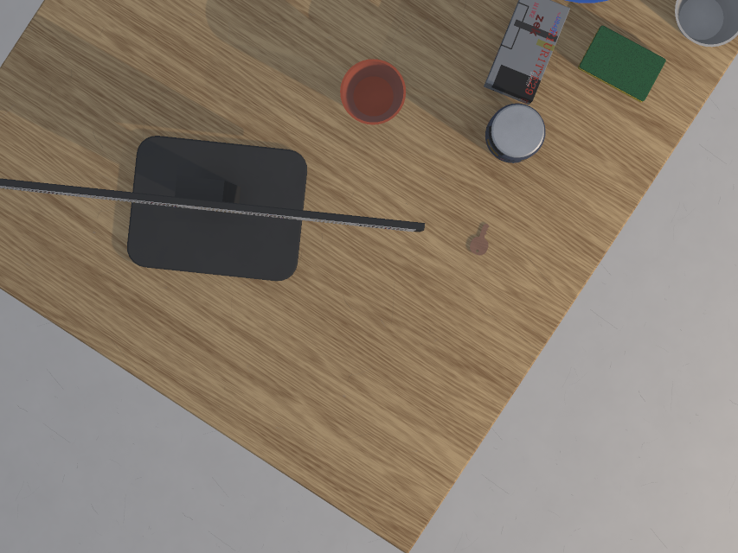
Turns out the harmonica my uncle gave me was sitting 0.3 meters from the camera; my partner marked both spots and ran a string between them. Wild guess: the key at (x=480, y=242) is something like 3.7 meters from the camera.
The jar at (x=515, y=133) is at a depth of 2.6 meters.
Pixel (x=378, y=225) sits 2.3 meters from the camera.
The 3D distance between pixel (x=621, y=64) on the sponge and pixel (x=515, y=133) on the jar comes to 0.2 meters.
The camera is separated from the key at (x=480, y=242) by 2.7 meters.
